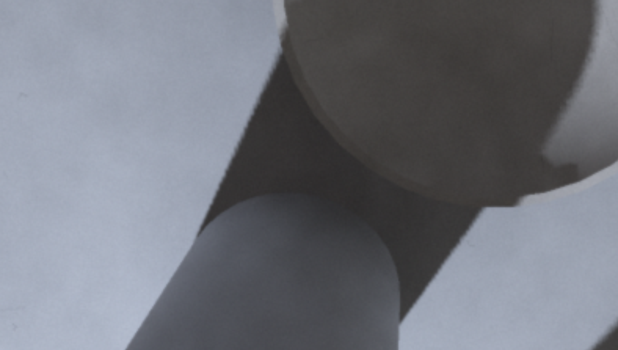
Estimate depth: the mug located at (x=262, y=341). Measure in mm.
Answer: About 187 millimetres from the camera.
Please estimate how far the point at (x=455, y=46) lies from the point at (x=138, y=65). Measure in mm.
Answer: Around 98 millimetres, point to point.
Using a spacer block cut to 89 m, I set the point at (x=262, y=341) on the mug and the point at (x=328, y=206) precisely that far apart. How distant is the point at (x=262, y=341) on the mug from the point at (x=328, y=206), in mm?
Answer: About 89 millimetres, going by the photo. Is 89 m a typo?
